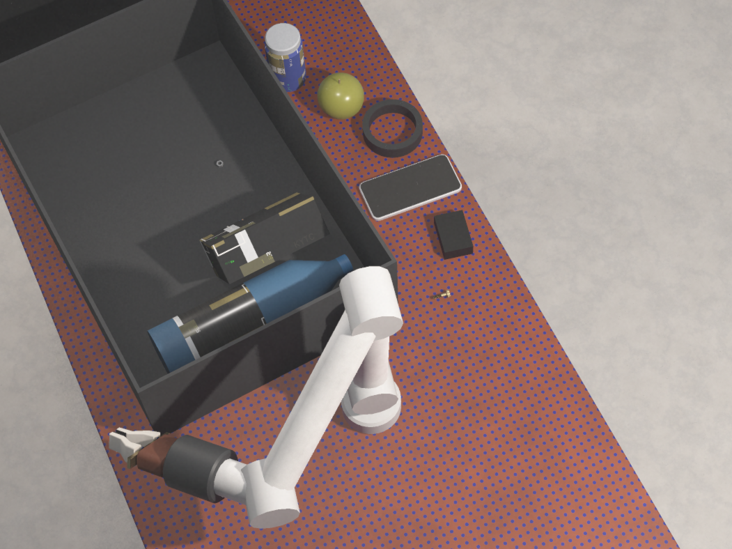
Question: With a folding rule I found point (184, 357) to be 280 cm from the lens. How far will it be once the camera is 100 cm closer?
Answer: 180 cm

